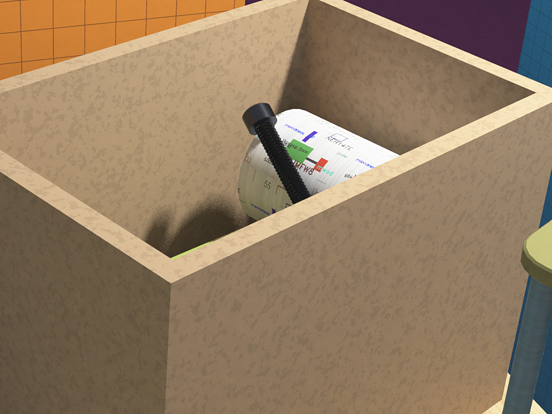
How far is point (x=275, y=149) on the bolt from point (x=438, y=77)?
roughly 10.9 cm
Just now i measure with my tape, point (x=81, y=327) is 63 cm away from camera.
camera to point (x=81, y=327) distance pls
63 cm
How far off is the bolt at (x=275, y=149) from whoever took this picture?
roughly 79.7 cm
